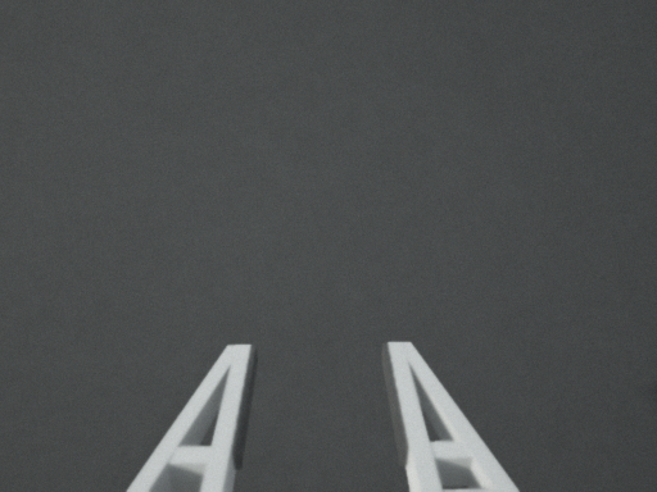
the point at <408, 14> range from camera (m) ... 0.232
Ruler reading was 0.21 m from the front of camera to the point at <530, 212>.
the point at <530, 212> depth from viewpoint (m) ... 0.21
